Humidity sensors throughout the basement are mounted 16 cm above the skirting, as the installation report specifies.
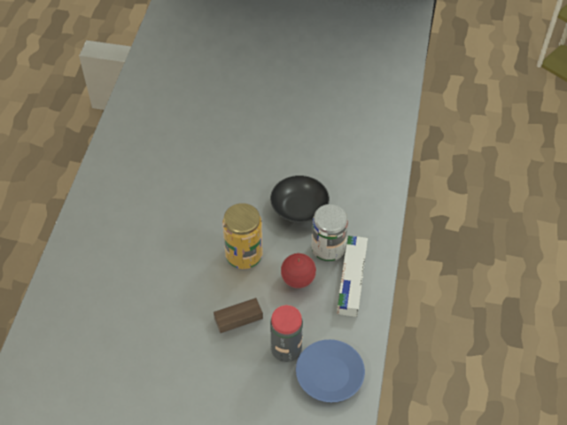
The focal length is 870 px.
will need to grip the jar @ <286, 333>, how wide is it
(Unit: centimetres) About 7 cm.
